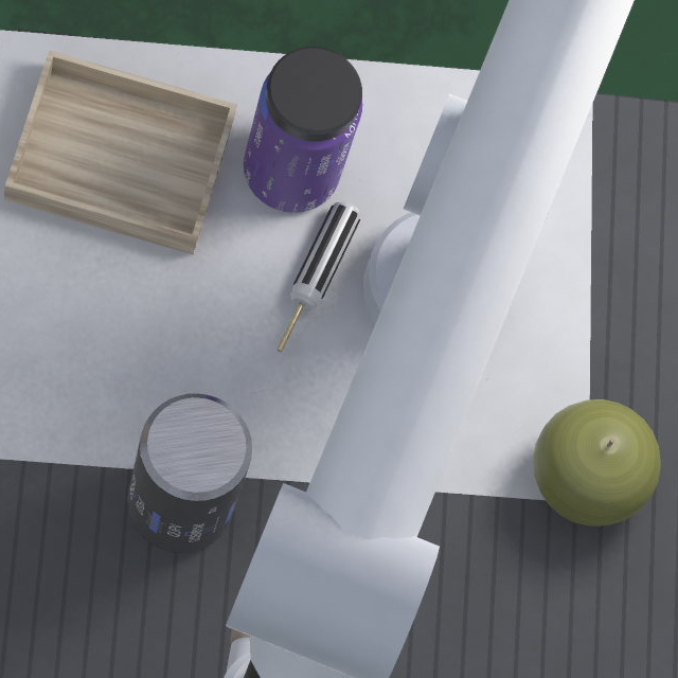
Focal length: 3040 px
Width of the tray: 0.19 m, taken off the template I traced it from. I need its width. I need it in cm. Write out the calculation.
Real size ≈ 19.0 cm (your figure)
There's nothing to calculate: the width is 19.0 cm.
